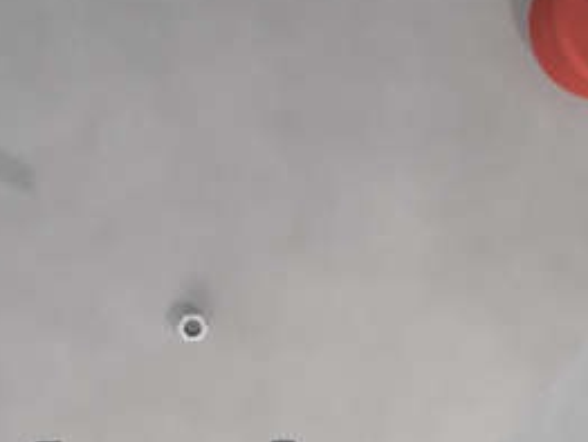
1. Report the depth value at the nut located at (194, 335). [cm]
24.2 cm.
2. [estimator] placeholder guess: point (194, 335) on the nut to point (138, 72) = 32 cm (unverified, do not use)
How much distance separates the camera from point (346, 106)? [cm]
25.9 cm.
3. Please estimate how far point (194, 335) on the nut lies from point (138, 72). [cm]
15.6 cm.
